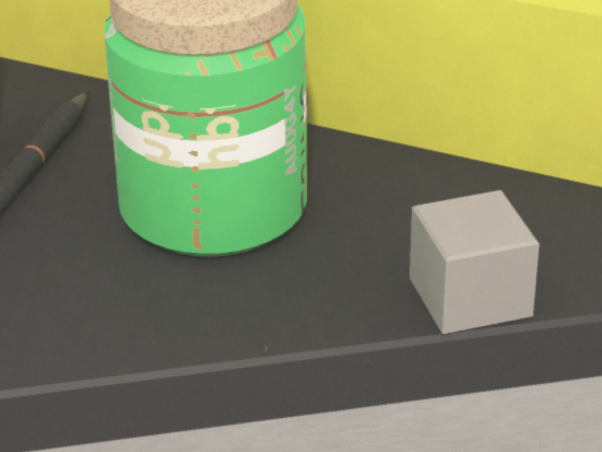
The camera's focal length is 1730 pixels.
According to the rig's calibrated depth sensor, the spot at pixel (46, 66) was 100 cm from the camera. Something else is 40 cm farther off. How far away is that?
140 cm

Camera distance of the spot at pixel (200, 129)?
Roughly 79.6 cm

